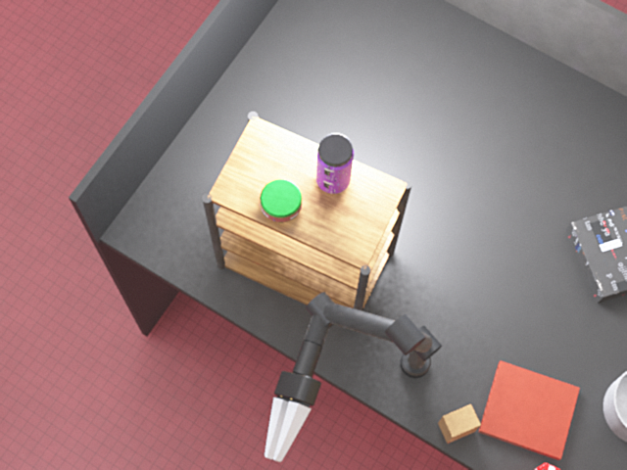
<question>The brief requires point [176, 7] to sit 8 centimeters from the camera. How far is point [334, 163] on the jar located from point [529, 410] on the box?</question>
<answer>80 centimeters.</answer>
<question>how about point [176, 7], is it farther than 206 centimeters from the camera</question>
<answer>Yes.</answer>
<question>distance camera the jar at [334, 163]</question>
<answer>197 centimeters.</answer>
